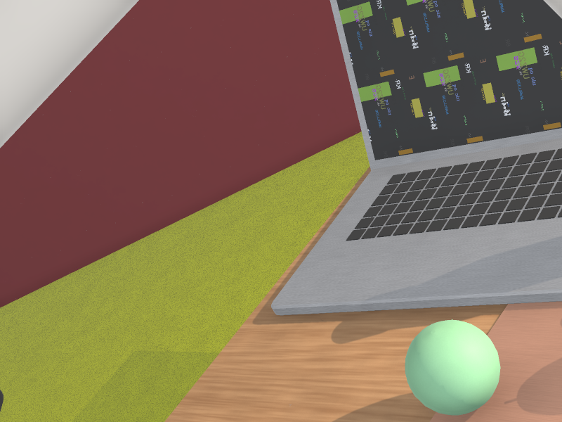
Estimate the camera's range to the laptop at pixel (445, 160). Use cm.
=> 105.8 cm
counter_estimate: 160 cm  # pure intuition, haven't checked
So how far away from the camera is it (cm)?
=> 105.8 cm
